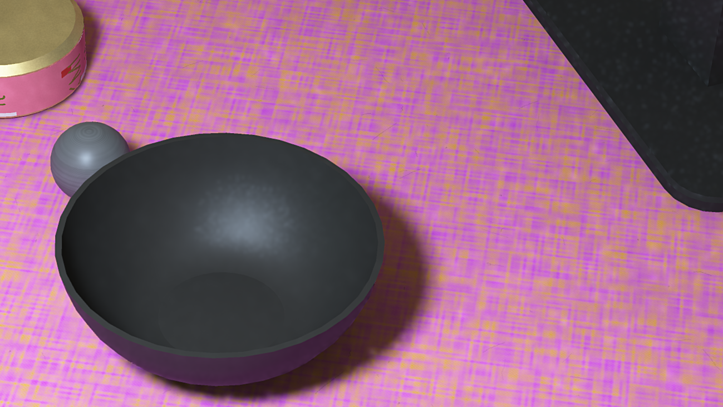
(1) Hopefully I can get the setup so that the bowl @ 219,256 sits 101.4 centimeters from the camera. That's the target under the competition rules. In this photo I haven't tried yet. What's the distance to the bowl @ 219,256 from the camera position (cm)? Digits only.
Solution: 101.9
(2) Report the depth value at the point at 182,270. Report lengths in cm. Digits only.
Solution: 101.2
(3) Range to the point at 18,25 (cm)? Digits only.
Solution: 109.9
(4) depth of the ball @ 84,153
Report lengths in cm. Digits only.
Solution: 102.5
